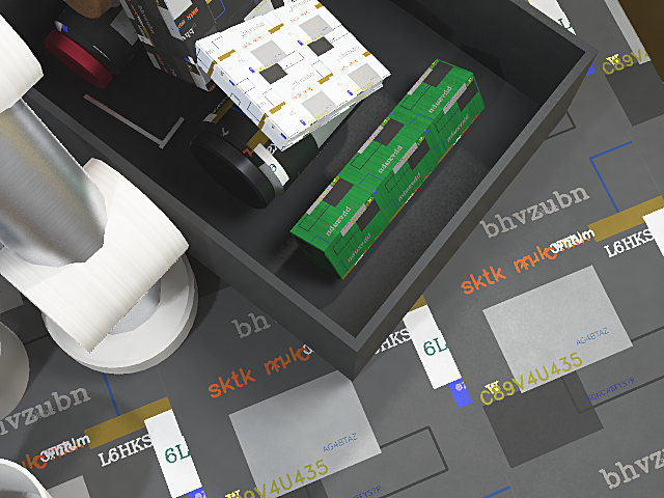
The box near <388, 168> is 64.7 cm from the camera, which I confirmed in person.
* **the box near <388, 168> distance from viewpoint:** 64.7 cm.
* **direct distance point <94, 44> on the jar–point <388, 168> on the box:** 19.9 cm.
